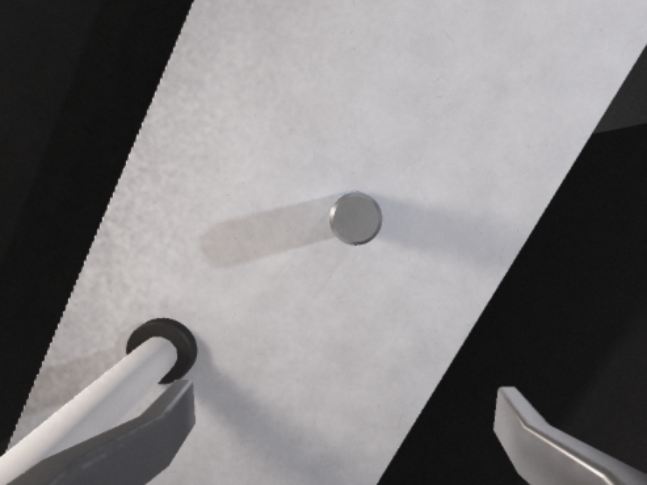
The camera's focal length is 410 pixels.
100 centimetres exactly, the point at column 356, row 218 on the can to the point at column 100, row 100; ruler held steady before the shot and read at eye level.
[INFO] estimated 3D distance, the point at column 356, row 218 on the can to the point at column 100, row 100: 100 centimetres.
